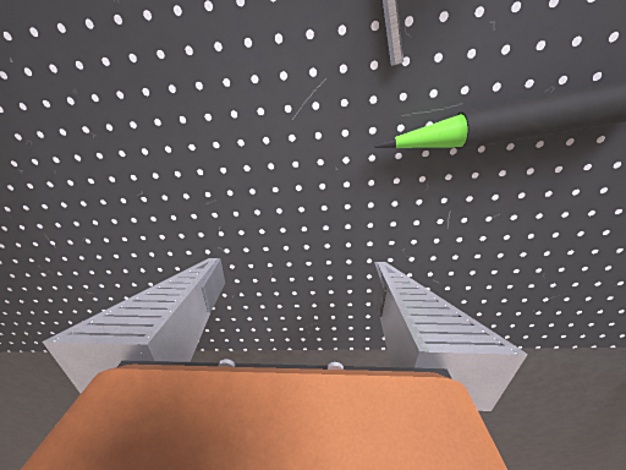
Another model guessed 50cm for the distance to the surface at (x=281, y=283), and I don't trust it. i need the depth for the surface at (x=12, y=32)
Approximately 12cm

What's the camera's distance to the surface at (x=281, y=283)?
Approximately 19.4cm

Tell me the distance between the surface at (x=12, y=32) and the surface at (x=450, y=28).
Approximately 20.3cm

